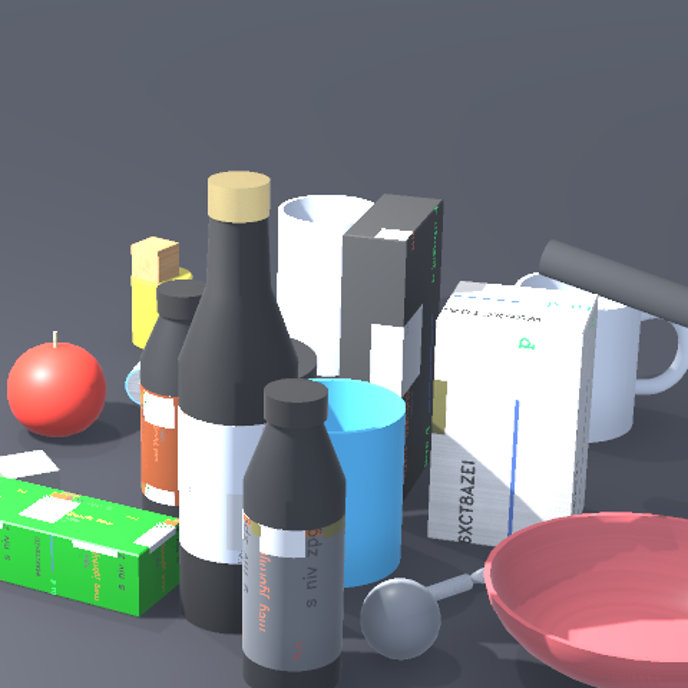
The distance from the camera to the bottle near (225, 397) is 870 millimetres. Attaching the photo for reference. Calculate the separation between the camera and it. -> 870 millimetres
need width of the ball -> 34 millimetres
